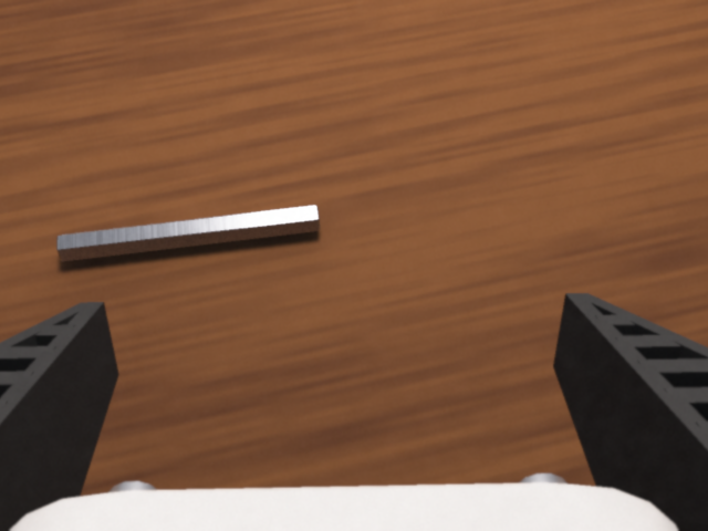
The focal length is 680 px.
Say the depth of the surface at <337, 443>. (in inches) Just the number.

7

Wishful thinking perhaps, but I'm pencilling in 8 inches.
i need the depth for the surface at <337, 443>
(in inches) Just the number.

7

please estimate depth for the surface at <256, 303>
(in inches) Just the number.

8

